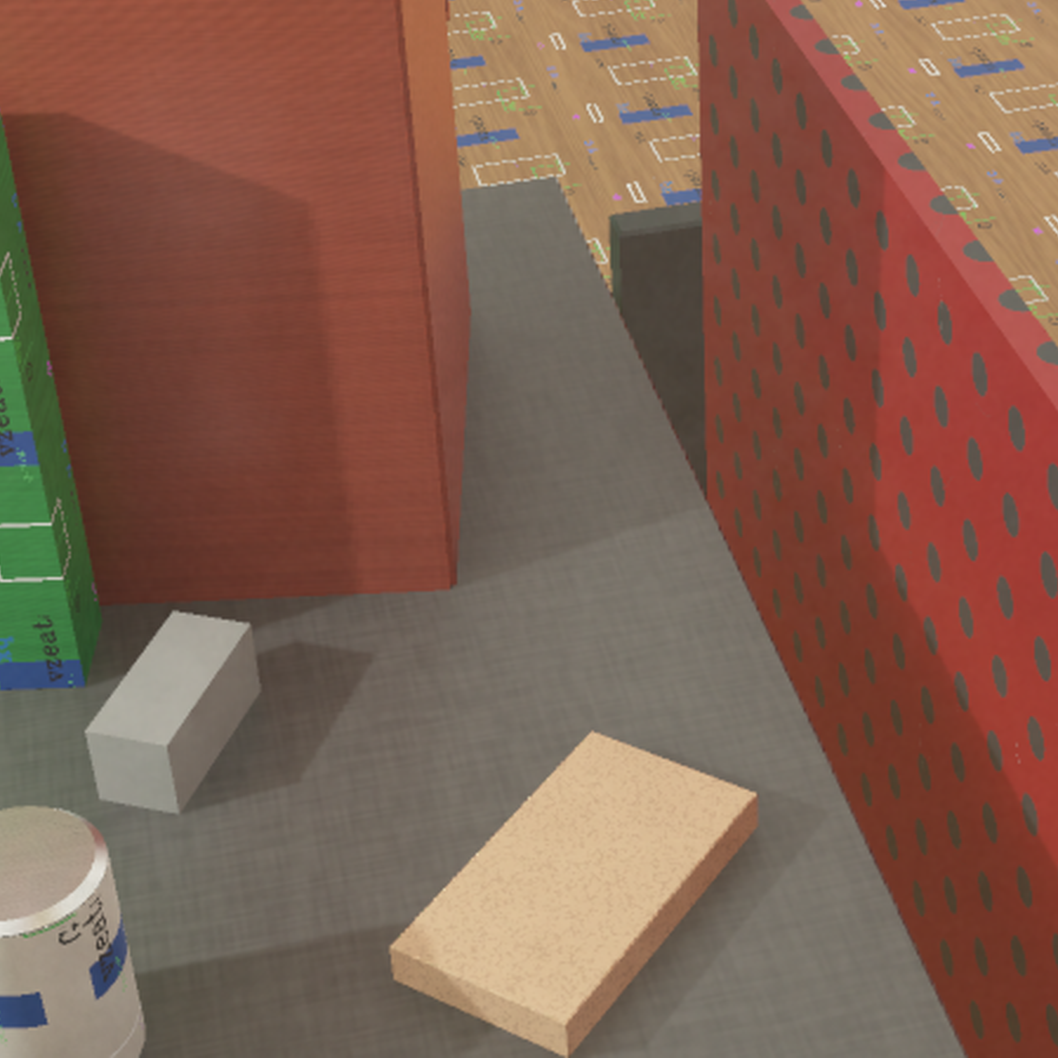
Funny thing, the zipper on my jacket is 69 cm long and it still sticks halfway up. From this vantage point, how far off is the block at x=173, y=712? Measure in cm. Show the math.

Physical size ≈ 10.6 cm
Edge pixels: (113, 801), (233, 619)
Size in pixels = √((233 - 113)² + (801 - 619)²) = 218 px
Focal length ≈ 2450 px
Depth = focal length × physical size / size in pixels = 2450 × 10.6 / 218 = 119.1 cm
